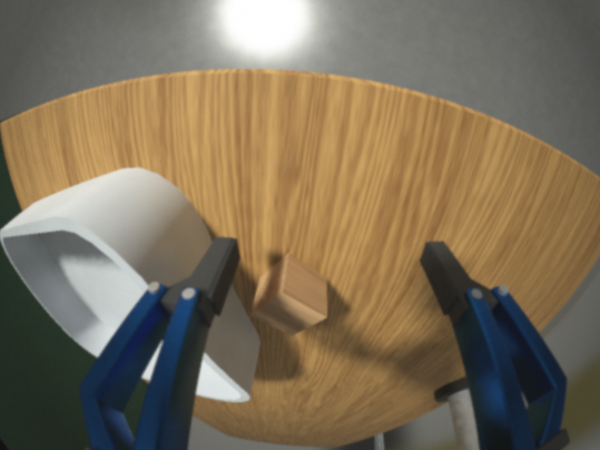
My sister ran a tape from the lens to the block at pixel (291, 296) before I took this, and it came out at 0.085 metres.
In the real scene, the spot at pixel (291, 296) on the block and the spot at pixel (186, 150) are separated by 0.067 metres, point to point.
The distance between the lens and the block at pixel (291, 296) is 0.085 metres.
